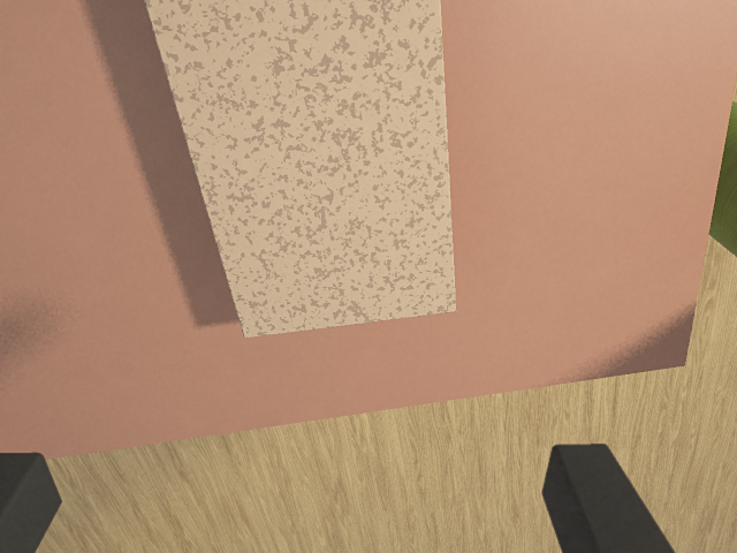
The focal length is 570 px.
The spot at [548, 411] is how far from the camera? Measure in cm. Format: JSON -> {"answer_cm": 125.8}
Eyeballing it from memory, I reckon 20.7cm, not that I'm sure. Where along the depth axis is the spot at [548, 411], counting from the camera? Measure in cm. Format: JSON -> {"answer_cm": 125.8}
